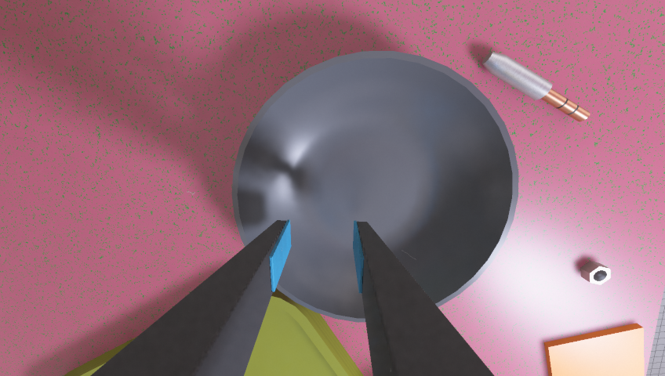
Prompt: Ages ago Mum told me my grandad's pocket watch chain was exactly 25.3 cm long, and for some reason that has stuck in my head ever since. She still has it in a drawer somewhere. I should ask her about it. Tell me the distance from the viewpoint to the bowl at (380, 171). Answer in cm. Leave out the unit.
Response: 15.2

